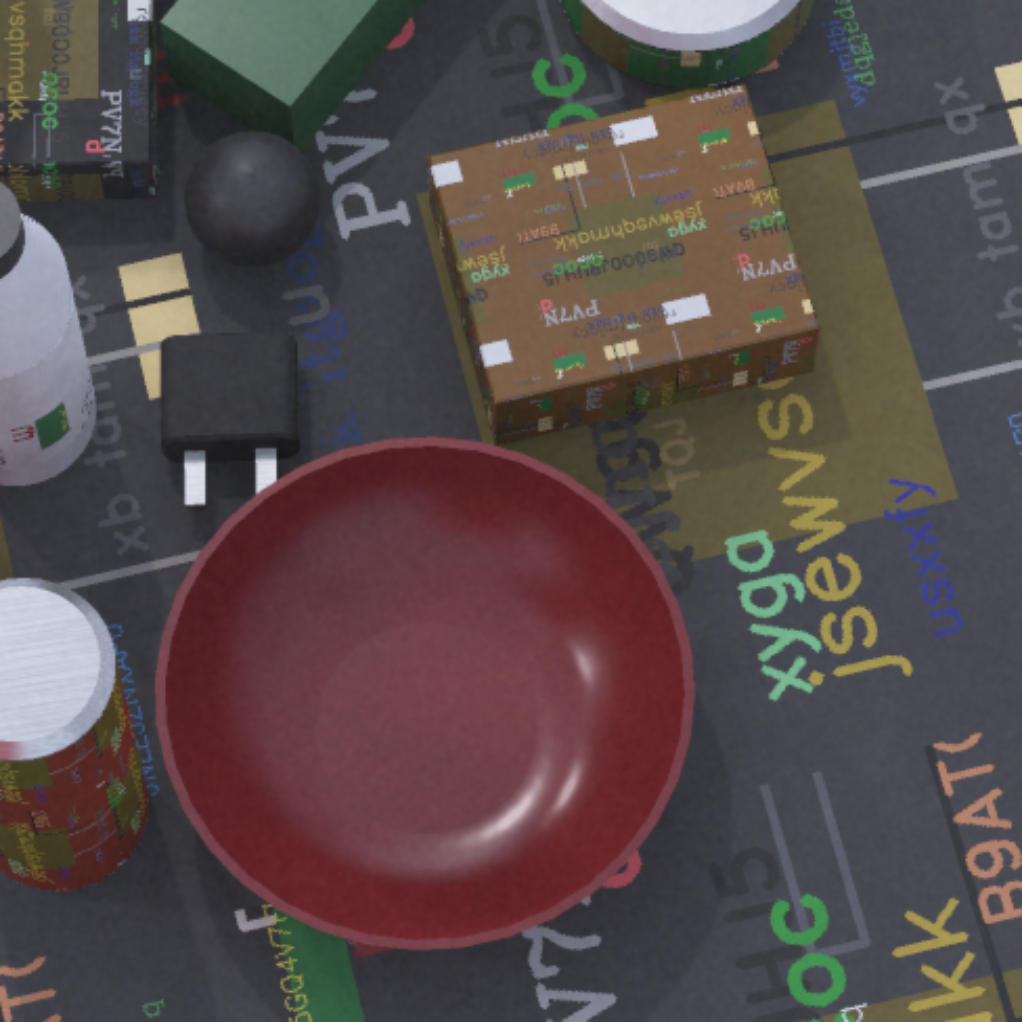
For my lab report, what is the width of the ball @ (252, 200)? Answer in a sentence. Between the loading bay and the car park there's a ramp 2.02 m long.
Edge to edge, the ball @ (252, 200) spans 0.04 m.
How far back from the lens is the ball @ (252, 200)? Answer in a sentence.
The z-distance from the camera to the ball @ (252, 200) is 1.42 m.
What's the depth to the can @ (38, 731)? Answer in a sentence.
The can @ (38, 731) sits 1.25 m from the camera.
